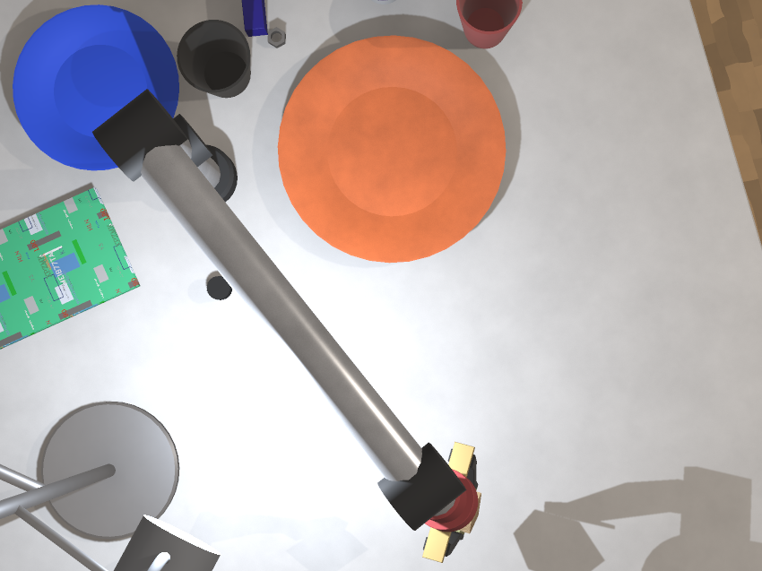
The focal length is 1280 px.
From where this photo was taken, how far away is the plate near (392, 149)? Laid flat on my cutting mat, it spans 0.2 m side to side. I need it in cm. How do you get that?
True span ≈ 20.0 cm (as stated)
Edge pixels: (311, 69), (472, 229)
Apparent span = √((472 − 311)² + (229 − 69)²) = 227 px
Depth = focal length × true span ÷ apparent span = 1280 × 20.0 ÷ 227 = 112.8 cm
